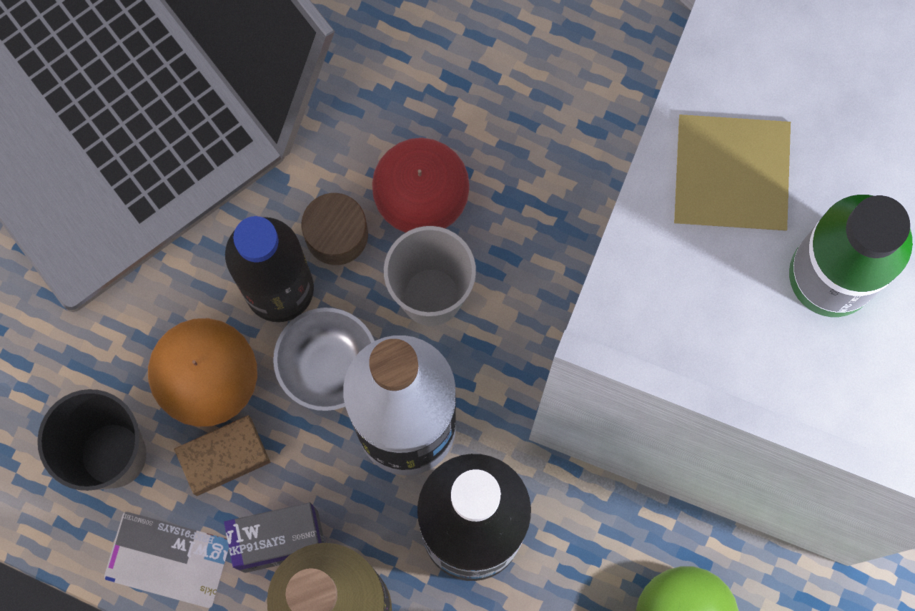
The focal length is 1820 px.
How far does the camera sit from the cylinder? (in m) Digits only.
1.407
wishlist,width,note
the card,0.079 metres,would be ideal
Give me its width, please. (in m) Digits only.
0.054
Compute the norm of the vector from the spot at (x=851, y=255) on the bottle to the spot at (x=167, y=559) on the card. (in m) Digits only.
0.657
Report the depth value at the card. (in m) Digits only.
1.391
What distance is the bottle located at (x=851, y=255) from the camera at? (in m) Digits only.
0.942
